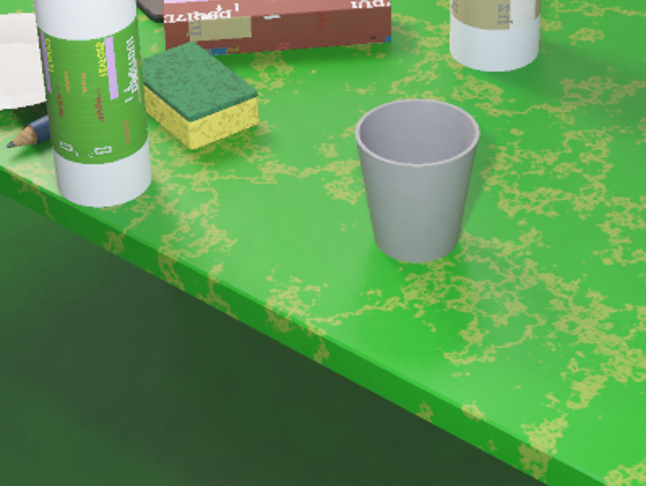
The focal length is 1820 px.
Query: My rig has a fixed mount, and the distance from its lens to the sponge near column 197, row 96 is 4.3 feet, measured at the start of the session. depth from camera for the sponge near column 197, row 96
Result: I'll go with the given 4.3 feet.
